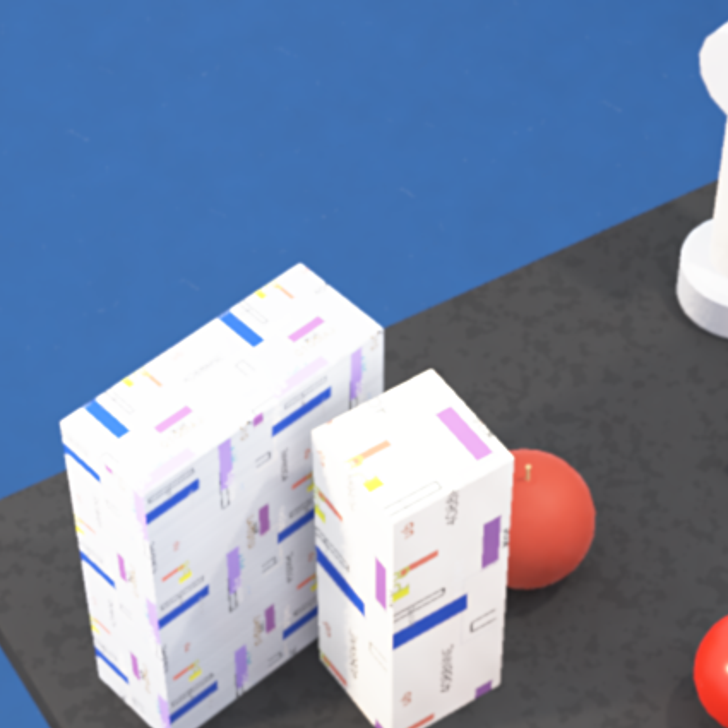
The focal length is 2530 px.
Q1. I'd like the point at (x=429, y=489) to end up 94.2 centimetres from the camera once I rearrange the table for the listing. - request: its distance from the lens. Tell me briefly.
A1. The camera sees the point at (x=429, y=489) at a depth of 119.8 centimetres.

